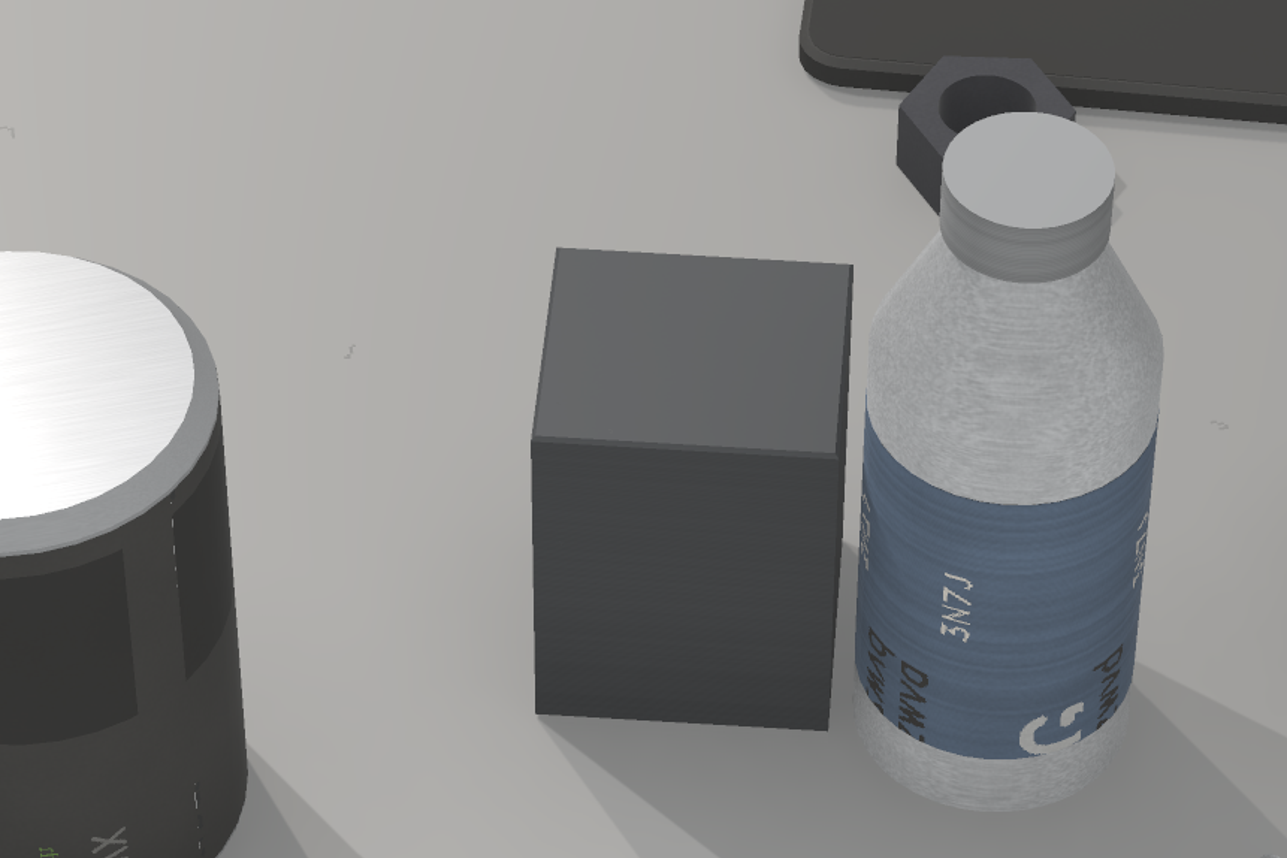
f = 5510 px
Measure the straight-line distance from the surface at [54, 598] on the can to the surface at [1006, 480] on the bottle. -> I'd say 16.8 centimetres.
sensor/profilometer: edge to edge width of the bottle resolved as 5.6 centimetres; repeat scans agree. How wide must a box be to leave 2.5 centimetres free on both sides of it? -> Going by the figure you gave, it's 10.6 centimetres.
